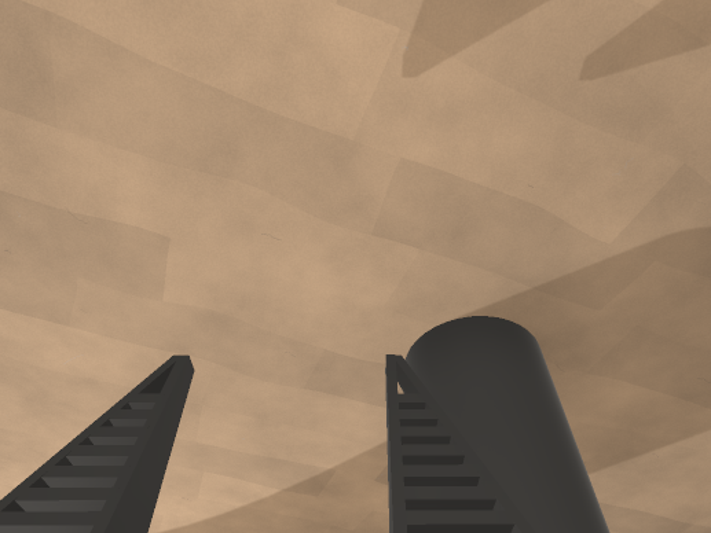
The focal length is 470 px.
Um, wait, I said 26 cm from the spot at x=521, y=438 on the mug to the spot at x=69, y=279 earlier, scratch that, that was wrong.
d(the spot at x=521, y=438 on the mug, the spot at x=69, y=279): 21.9 cm
